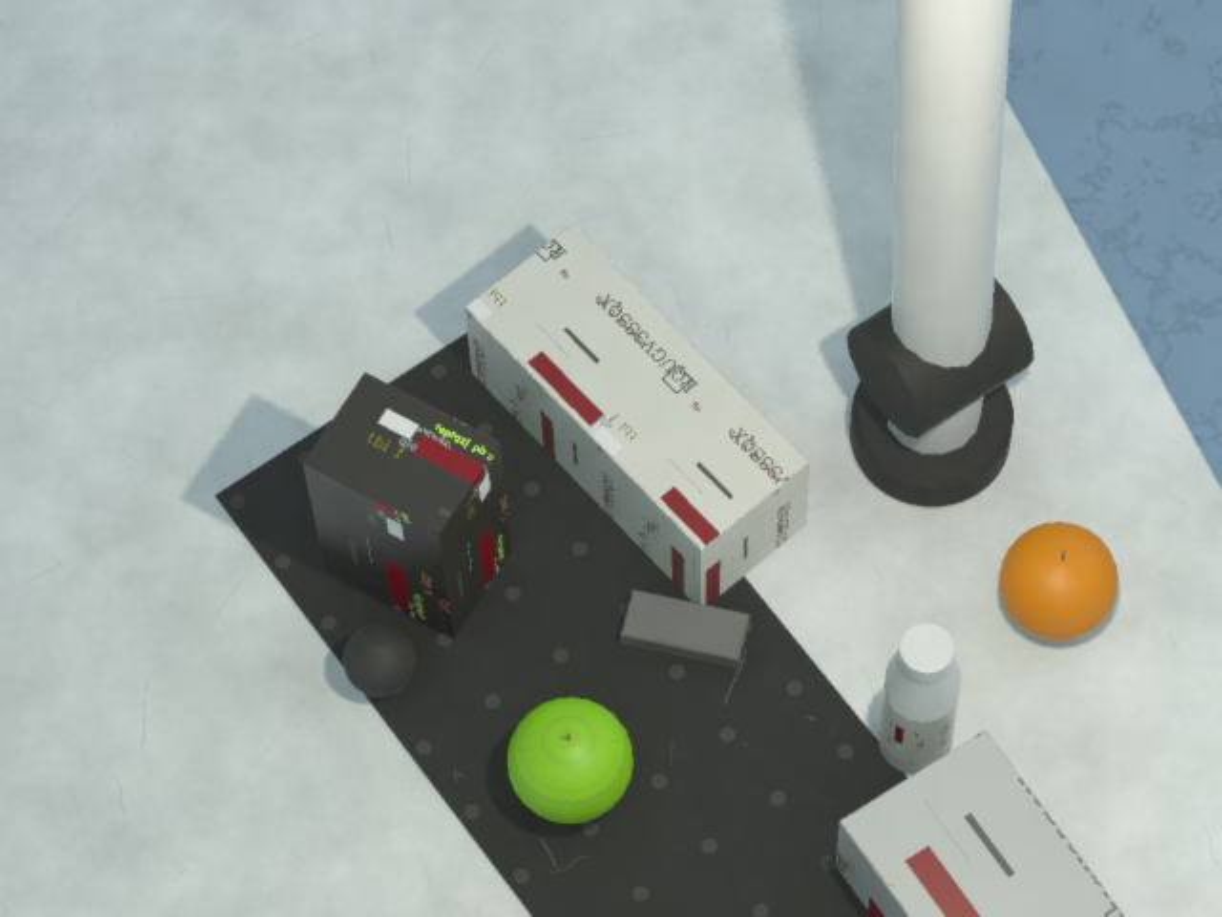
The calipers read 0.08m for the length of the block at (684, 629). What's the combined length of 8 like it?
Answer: 0.64m.
